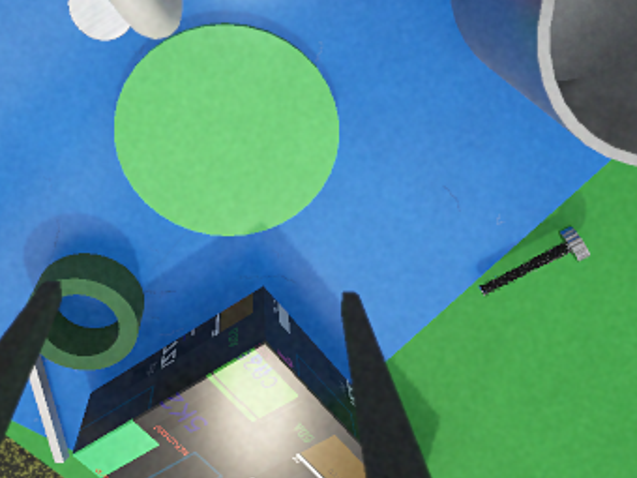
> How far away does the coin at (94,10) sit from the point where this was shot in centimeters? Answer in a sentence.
I'd estimate 21.2 centimetres.
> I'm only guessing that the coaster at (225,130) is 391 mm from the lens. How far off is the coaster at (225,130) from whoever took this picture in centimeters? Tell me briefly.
23.8 centimetres from the camera.
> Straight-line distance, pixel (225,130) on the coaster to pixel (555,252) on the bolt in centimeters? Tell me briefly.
Approximately 14.6 centimetres.
